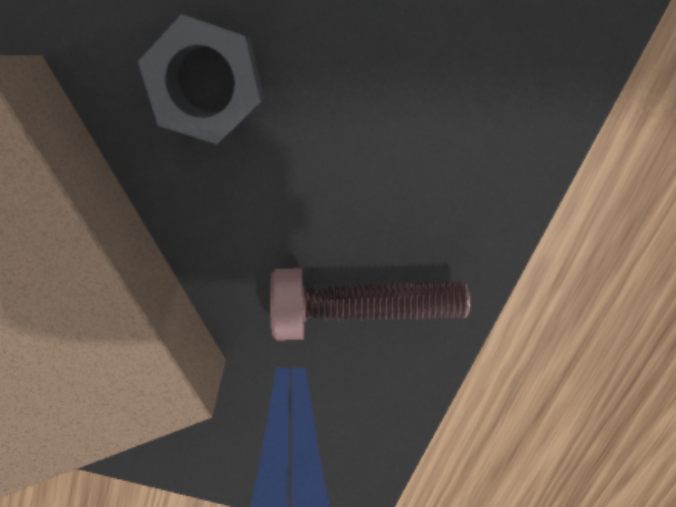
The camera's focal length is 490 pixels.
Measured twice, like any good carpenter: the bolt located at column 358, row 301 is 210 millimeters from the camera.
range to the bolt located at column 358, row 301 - 210 millimeters
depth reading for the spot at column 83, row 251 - 168 millimeters
